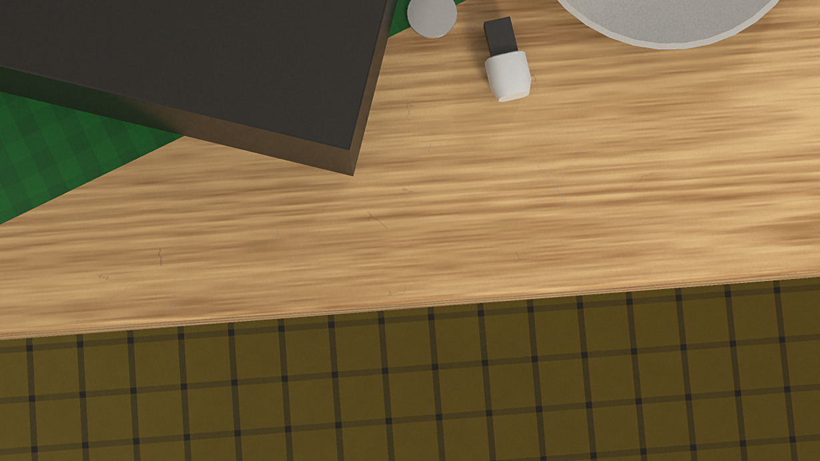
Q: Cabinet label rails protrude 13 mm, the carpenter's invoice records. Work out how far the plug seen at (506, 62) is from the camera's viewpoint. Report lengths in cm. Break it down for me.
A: Physical size ≈ 4.0 cm
Edges: (495, 19), (514, 99)
Apparent size = √((514 − 495)² + (99 − 19)²) = 82 px
Focal length ≈ 2020 px
Depth = focal length × physical size ÷ apparent size = 2020 × 4.0 ÷ 82 = 98.5 cm
